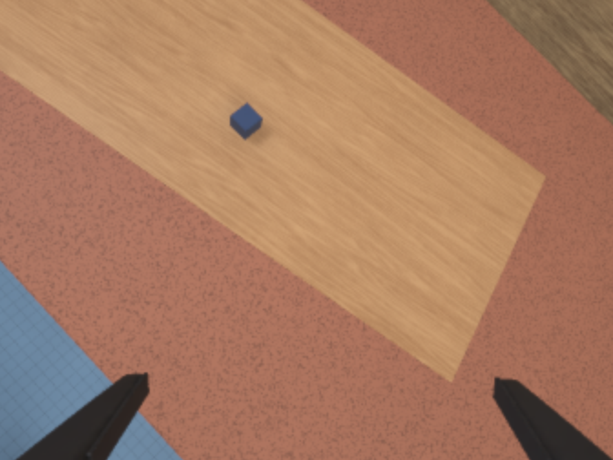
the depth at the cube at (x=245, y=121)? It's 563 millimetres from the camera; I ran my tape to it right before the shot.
563 millimetres
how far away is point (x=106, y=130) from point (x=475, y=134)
517 millimetres
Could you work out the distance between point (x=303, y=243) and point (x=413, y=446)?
276 millimetres
